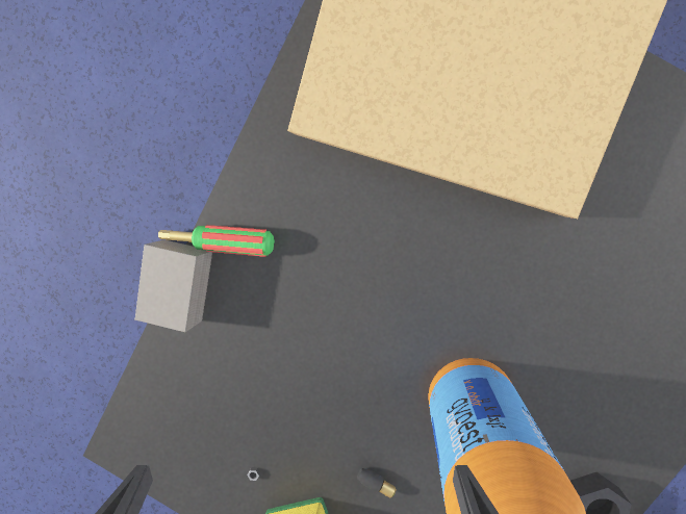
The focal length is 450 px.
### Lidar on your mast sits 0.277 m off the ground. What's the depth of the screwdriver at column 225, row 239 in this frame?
approx. 0.356 m

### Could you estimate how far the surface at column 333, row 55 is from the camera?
approx. 0.322 m

